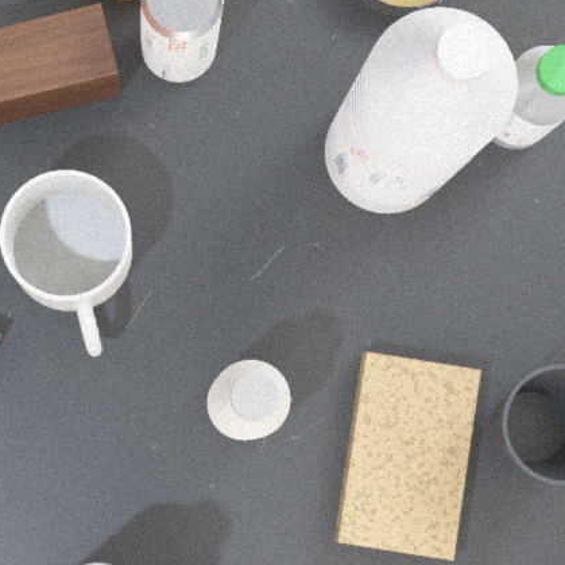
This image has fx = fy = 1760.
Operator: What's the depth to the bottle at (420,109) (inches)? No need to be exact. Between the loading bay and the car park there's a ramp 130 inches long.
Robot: 39 inches
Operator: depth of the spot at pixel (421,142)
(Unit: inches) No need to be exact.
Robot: 40 inches
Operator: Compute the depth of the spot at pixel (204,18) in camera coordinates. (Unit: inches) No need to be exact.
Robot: 44 inches
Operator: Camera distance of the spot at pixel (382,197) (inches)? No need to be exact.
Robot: 47 inches
